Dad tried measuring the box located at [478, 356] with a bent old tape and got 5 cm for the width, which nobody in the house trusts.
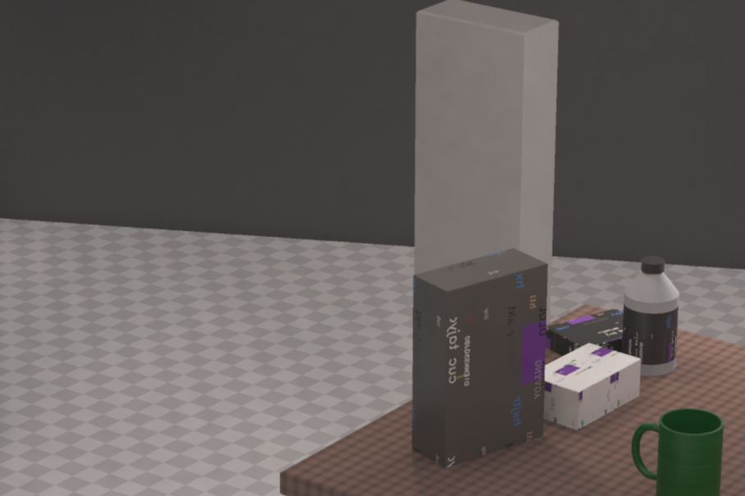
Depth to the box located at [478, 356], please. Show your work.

True span ≈ 16.4 cm
Edge pixels: (413, 357), (545, 358)
Span in the image = sqrt((545 - 413)^2 + (358 - 357)^2) = 132 px
Focal length ≈ 2650 px
Depth = focal length * true span / span in the image = 2650 * 16.4 / 132 = 329.2 cm
